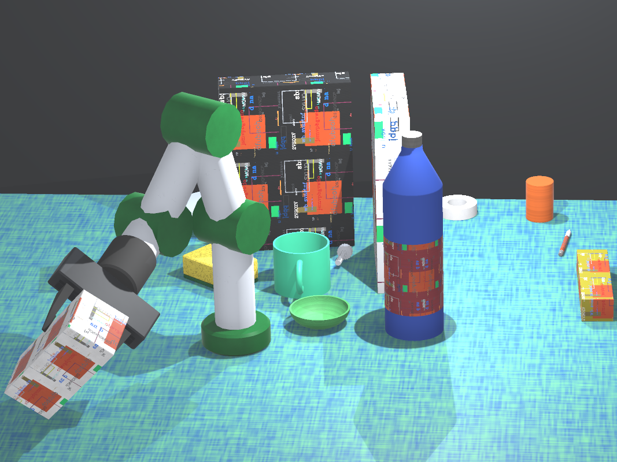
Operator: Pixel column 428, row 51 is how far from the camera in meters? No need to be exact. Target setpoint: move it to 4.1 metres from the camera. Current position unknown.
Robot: 4.5
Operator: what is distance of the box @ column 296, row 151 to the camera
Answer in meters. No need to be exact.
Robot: 3.9
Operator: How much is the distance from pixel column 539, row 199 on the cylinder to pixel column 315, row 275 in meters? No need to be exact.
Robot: 0.5
